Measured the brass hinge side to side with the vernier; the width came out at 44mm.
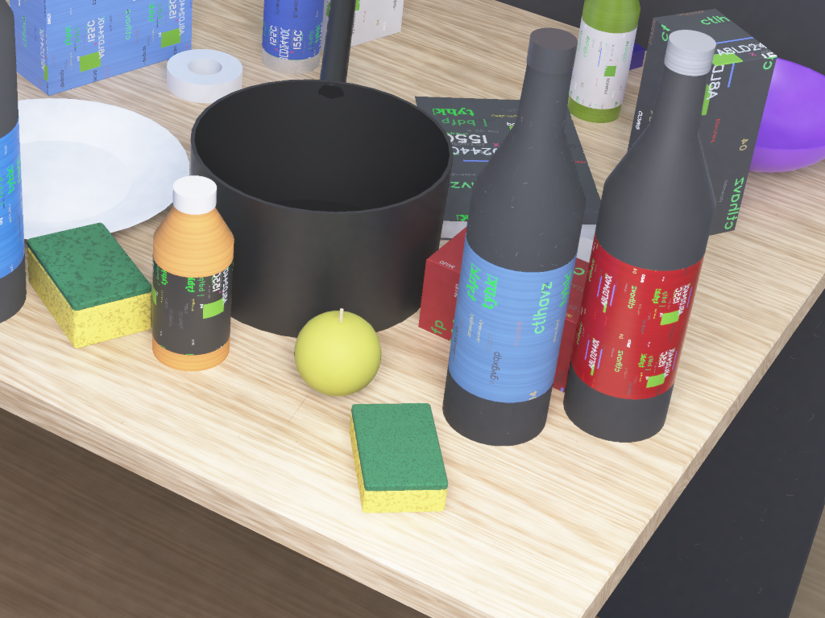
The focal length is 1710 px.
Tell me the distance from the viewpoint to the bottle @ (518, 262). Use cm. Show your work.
Physical span ≈ 7.4 cm
Edges: (467, 227), (577, 246)
Span in pixels = sqrt((577 - 467)^2 + (246 - 227)^2) = 112 px
Depth = focal length * physical span / span in pixels = 1710 * 7.4 / 112 = 113.0 cm
